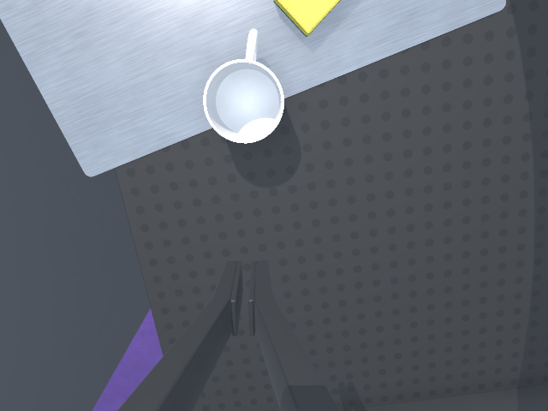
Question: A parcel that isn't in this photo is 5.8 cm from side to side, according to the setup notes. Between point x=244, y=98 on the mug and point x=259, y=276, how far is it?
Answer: 37.4 cm

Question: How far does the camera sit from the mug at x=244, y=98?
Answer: 47.5 cm

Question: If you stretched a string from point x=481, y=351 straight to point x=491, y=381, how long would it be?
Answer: 6.5 cm

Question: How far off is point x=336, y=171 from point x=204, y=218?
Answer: 20.1 cm

